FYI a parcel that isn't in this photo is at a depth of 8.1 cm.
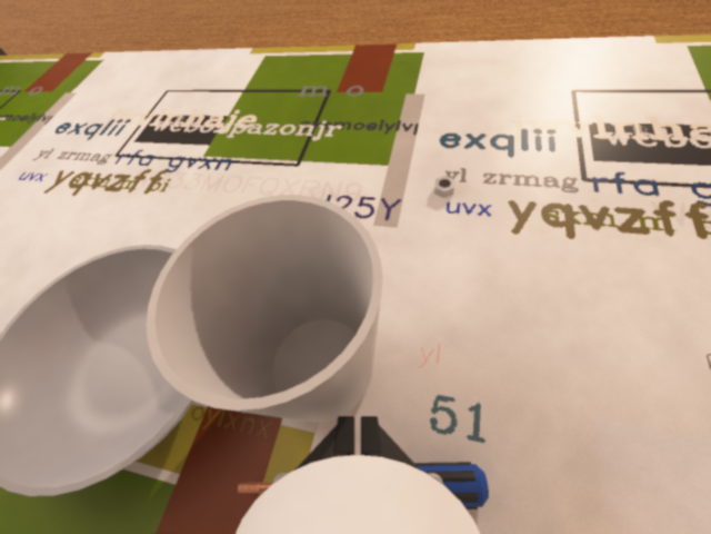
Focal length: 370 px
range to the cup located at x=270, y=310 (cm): 19
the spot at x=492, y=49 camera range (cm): 34
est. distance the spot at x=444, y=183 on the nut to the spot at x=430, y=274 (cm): 7
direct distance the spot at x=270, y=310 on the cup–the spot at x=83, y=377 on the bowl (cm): 12
